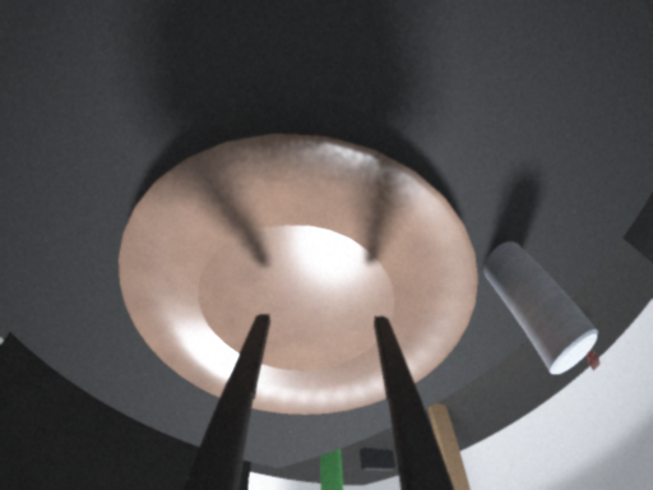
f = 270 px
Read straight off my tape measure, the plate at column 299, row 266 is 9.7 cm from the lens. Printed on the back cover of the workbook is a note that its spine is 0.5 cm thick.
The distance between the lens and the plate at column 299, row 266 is 9.7 cm.
